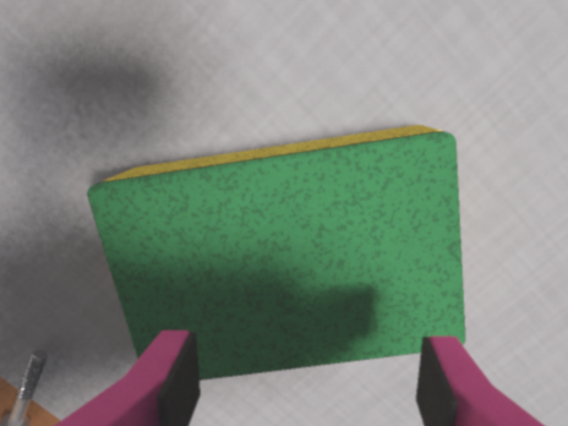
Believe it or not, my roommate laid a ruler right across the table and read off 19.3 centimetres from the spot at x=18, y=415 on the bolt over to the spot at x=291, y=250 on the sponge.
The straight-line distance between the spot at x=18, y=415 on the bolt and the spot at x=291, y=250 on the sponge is 19.3 centimetres.
